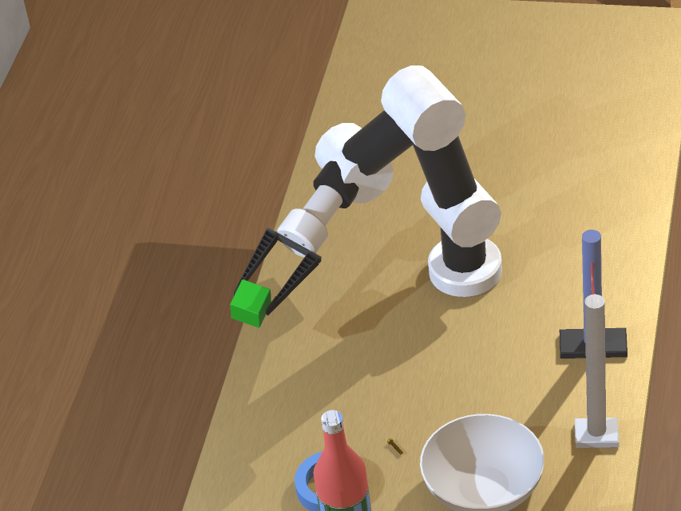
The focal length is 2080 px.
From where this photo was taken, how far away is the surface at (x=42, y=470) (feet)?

13.5 ft

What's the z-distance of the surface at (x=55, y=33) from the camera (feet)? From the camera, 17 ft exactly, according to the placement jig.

17 ft

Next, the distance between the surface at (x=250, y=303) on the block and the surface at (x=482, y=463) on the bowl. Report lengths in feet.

1.5 ft

